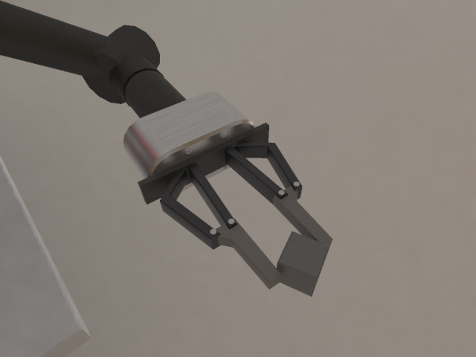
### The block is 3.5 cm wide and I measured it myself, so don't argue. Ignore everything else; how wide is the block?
3.5 cm wide.

